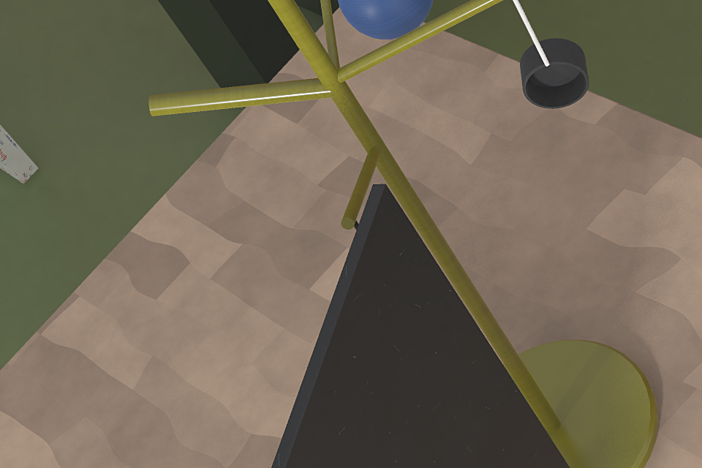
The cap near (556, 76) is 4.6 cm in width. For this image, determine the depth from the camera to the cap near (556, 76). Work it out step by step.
True span ≈ 4.6 cm (your figure)
Opposite edges: (521, 77), (586, 69)
Apparent span = √((586 − 521)² + (77 − 69)²) = 65 px
Focal length ≈ 1690 px
Distance from the camera = focal length × true span ÷ apparent span = 1690 × 4.6 ÷ 65 = 119.6 cm
